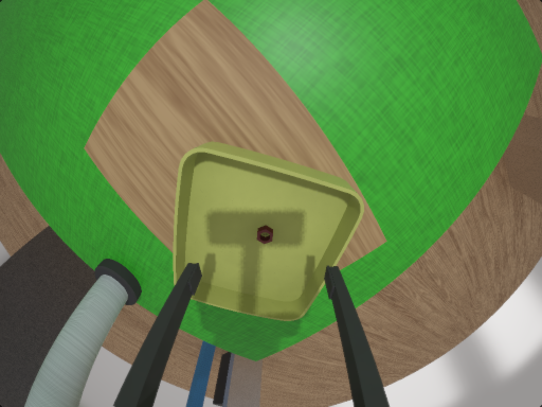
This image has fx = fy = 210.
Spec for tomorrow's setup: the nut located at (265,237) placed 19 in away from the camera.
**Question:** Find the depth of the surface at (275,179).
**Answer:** 8 in

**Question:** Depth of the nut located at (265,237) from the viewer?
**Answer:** 9 in

